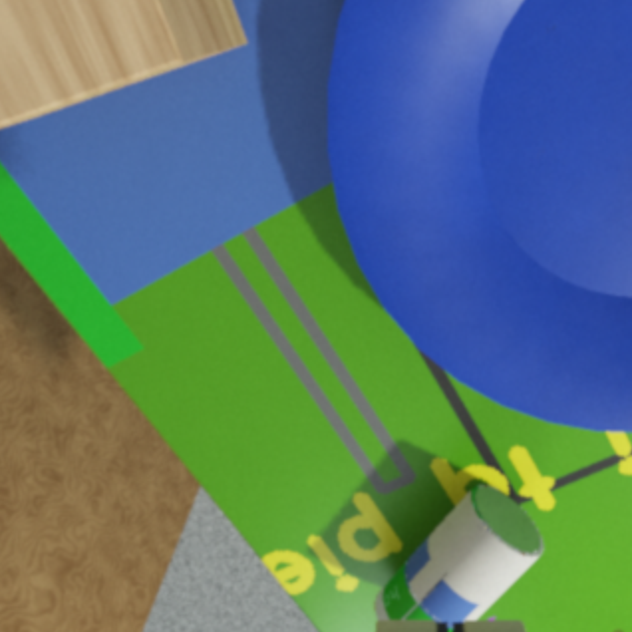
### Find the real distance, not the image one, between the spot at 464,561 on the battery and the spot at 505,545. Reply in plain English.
As the crow flies, the spot at 464,561 on the battery to the spot at 505,545 is 1.3 cm.

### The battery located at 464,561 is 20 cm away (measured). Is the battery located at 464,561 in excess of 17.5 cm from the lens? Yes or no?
yes

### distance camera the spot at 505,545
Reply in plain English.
Seen from the camera, the spot at 505,545 lies at a depth of 19.4 cm.

